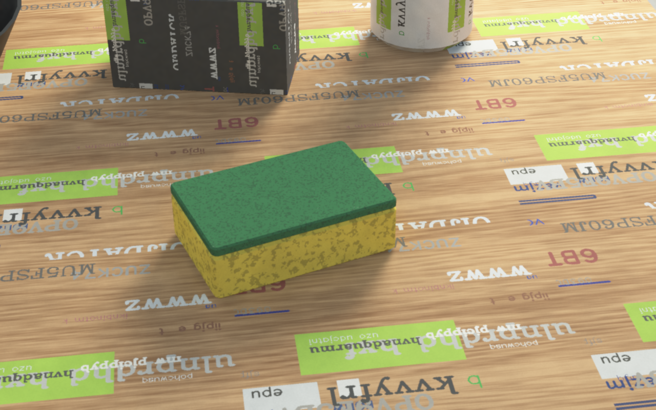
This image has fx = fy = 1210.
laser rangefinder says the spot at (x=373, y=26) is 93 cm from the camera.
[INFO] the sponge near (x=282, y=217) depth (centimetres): 67.8
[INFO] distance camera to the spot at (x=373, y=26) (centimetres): 93
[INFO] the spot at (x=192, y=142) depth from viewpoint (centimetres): 81.5
